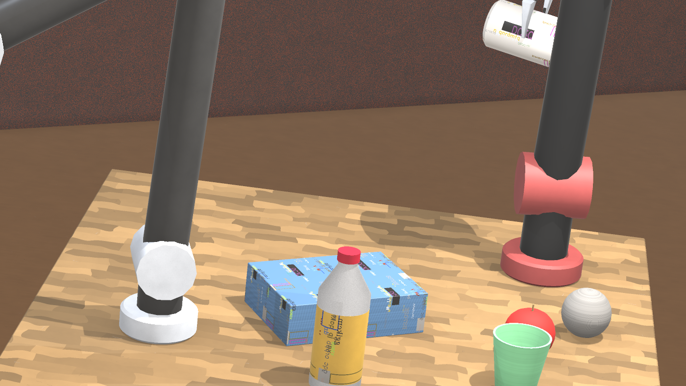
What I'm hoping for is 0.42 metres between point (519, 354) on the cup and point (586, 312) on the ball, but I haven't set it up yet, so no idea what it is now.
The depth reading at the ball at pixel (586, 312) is 2.99 metres.
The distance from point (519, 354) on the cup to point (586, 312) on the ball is 0.23 metres.
